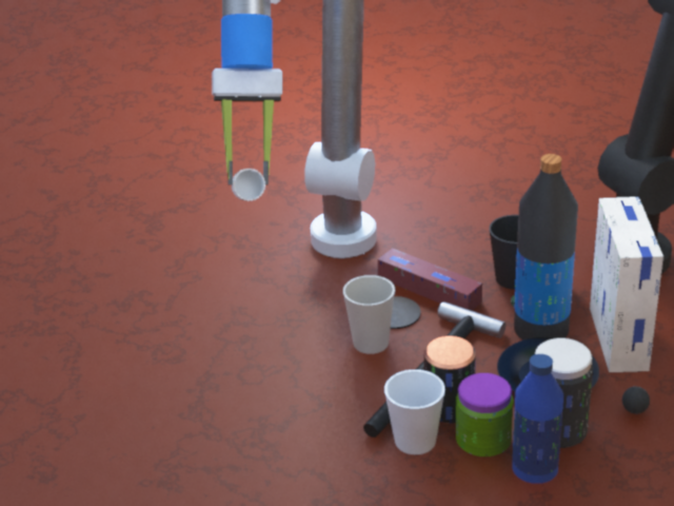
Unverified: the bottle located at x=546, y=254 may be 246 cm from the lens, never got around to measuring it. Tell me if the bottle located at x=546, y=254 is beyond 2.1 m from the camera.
No.
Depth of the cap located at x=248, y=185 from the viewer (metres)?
1.72
